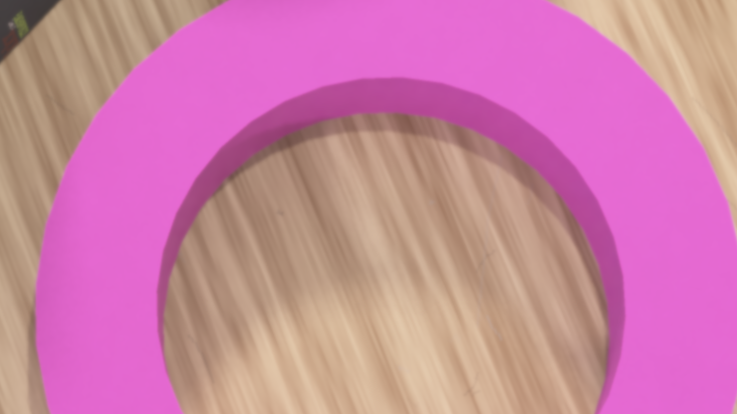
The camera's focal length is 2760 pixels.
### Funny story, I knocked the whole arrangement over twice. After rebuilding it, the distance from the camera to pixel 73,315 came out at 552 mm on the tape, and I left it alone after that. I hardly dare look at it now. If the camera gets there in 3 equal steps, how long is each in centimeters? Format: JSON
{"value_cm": 18.4}

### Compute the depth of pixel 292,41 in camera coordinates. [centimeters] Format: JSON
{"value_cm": 56.5}

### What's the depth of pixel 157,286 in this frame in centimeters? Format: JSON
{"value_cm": 55.5}

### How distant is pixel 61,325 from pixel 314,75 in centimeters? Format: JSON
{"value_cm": 7.3}

